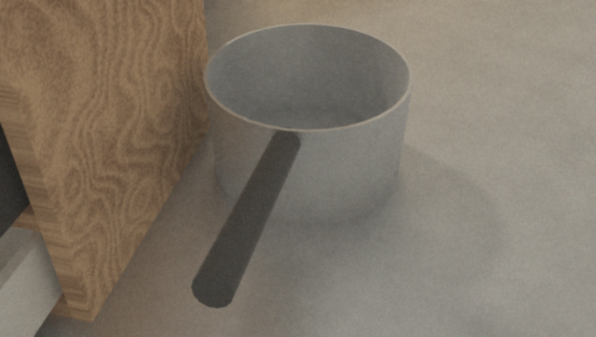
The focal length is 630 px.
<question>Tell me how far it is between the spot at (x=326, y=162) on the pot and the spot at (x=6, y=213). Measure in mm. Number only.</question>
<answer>217</answer>
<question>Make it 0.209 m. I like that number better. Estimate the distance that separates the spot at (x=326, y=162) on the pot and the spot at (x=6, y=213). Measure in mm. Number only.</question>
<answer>217</answer>
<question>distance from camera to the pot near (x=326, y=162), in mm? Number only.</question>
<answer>464</answer>
